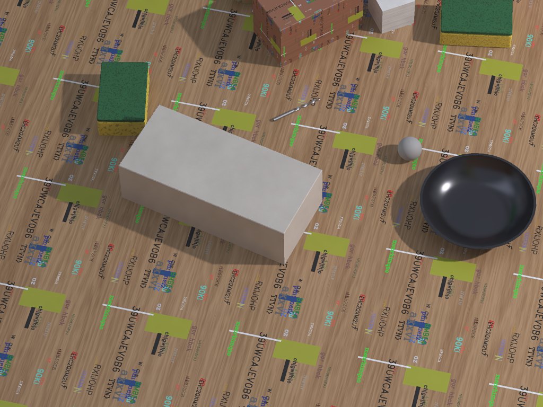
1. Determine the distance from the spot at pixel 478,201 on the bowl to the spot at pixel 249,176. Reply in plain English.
That's roughly 0.28 meters.
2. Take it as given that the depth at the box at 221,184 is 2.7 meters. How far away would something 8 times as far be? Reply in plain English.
It works out to 21.6 meters.
